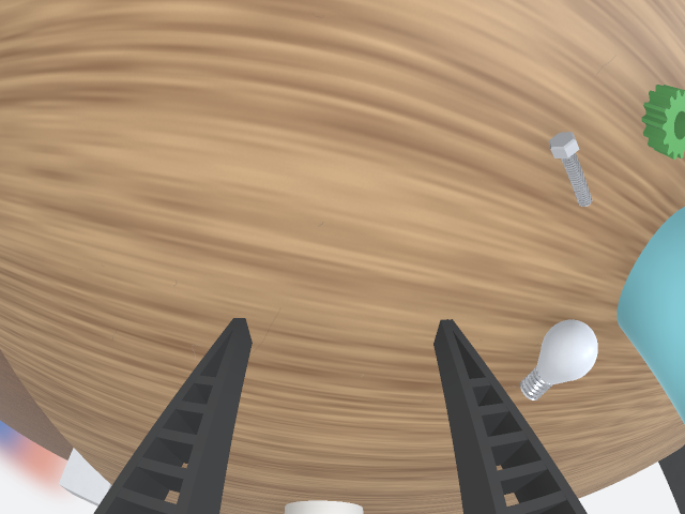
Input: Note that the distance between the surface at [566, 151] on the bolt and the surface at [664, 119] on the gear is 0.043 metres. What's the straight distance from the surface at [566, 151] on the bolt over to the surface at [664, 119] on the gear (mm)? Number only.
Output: 43
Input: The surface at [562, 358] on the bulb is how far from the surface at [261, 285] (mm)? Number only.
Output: 106
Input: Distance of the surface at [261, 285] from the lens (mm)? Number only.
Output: 95
